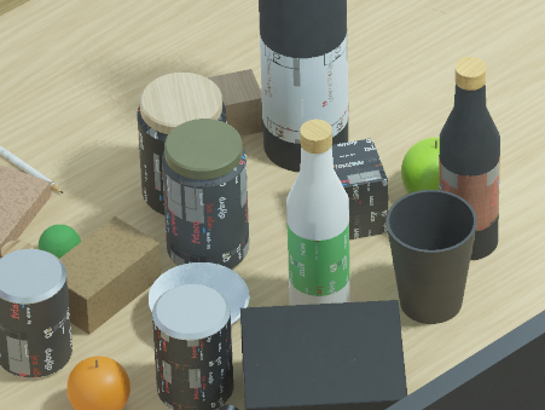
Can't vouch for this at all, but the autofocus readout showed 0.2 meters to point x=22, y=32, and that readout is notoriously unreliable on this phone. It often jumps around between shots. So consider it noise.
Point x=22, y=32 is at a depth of 4.23 meters.
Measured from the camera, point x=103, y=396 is 3.78 meters away.
